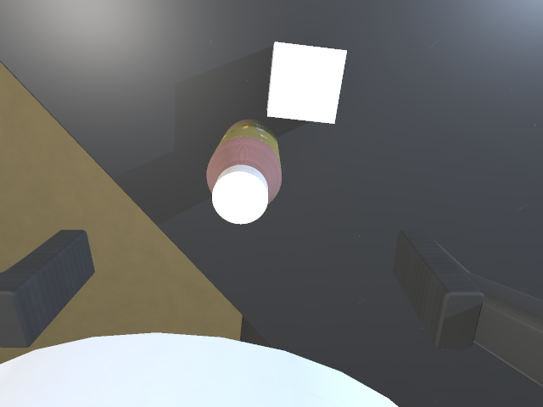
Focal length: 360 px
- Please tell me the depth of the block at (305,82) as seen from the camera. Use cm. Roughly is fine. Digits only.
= 24
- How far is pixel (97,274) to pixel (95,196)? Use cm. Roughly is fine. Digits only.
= 31
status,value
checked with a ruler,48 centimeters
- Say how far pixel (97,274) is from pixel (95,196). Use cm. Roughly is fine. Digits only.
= 48
